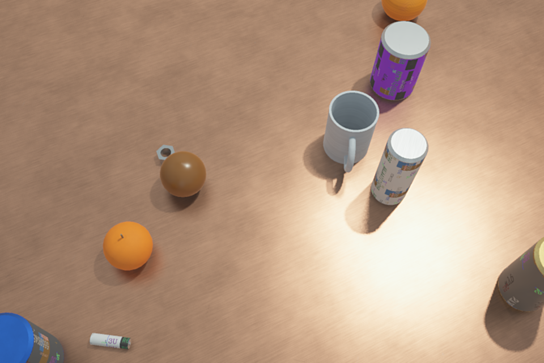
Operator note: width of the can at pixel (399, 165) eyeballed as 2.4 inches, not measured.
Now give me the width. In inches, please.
2 inches

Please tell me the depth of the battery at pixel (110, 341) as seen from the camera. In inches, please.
27.4 inches

